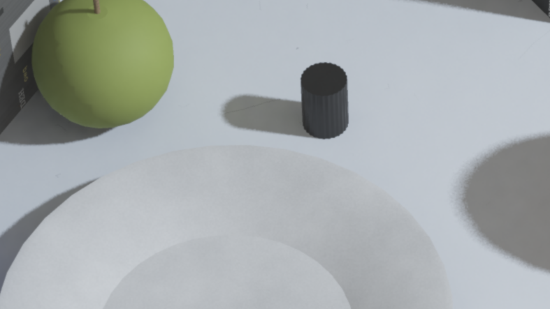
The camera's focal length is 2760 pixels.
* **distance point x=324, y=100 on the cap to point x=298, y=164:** 0.03 m
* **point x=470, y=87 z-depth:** 1.19 m
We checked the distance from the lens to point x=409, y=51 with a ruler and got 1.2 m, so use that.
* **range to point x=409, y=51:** 1.2 m
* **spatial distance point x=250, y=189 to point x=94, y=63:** 0.08 m
